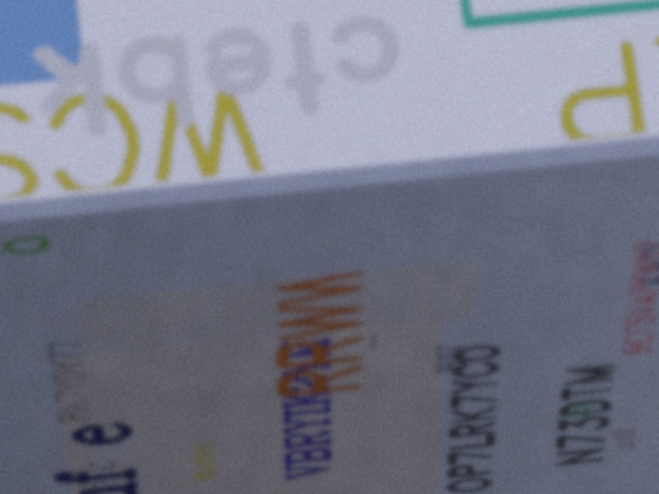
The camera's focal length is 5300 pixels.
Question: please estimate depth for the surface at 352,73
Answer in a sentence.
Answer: The depth at the surface at 352,73 is 12 in.

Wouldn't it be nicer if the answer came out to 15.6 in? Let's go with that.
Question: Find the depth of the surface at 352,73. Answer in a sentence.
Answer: Measured from the camera, the surface at 352,73 is 12 in away.

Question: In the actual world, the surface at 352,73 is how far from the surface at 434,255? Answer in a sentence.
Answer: Taking depth into account, the surface at 352,73 and the surface at 434,255 are 0.6 in apart.

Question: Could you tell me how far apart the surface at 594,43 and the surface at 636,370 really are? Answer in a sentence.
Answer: The Euclidean distance from the surface at 594,43 to the surface at 636,370 measures 1.3 in.

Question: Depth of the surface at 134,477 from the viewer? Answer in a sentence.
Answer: The depth of the surface at 134,477 is 13.3 in.

